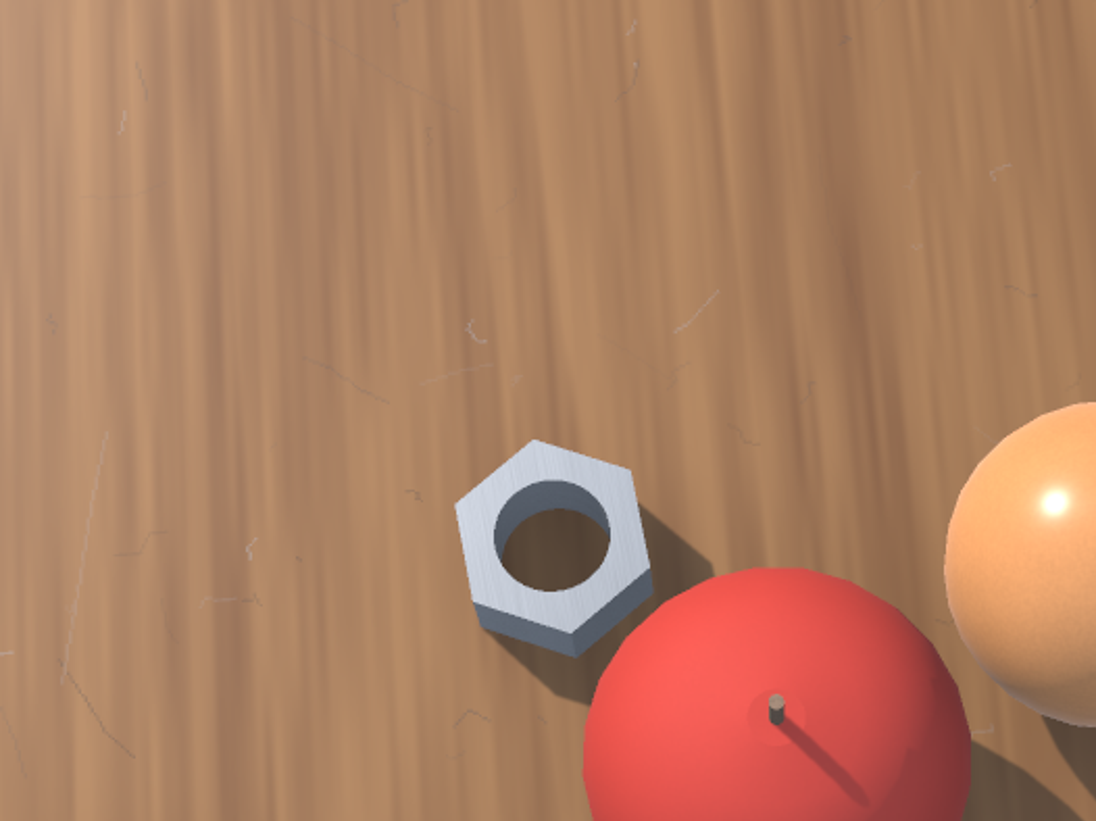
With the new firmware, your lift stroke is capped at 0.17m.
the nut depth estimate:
0.6m
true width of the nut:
0.03m
